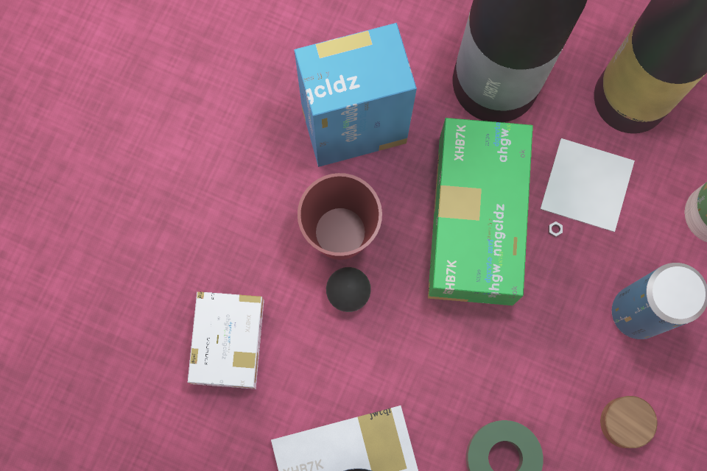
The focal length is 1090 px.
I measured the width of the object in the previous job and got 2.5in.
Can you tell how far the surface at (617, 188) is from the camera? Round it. Roughly 42in
